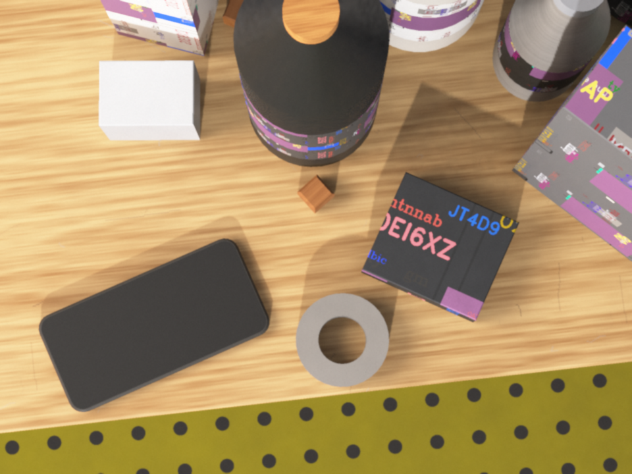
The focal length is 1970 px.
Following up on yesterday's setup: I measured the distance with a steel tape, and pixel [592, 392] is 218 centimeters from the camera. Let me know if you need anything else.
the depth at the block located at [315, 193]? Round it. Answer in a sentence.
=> Along the camera's viewing axis, the block located at [315, 193] is 133 centimeters out.
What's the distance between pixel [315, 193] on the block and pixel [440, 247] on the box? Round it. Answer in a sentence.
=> A straight line from pixel [315, 193] on the block to pixel [440, 247] on the box would be 9 centimeters long.
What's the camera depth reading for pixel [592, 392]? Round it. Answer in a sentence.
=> Seen from the camera, pixel [592, 392] lies at a depth of 218 centimeters.
